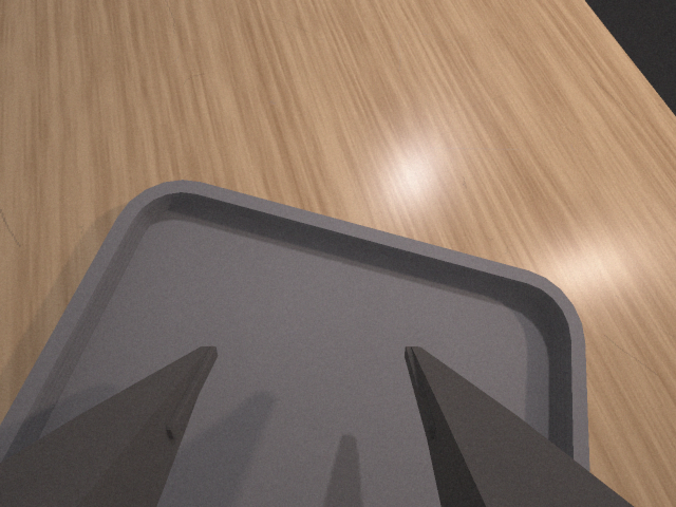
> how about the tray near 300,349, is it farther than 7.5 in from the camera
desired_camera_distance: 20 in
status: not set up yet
no
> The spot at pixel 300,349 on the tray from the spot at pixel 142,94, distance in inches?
7.1
